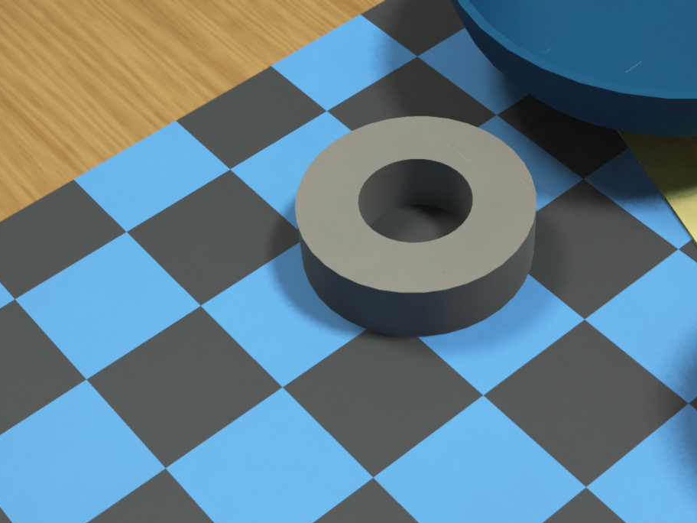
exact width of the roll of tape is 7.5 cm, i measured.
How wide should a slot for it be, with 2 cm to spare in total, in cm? That would be 9.5 cm.
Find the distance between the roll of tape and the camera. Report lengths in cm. 40.5 cm from the camera.
